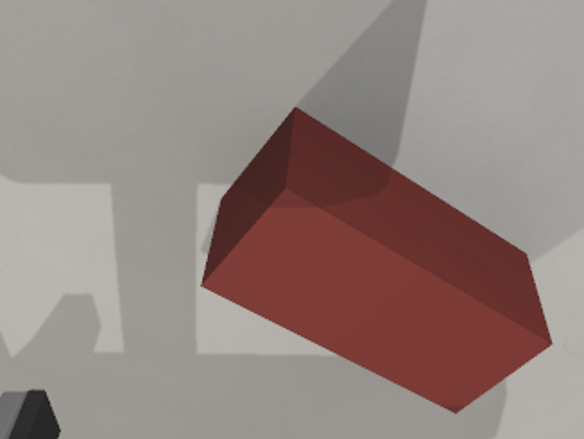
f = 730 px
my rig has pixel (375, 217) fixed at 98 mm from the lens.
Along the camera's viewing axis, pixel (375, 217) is 98 mm out.
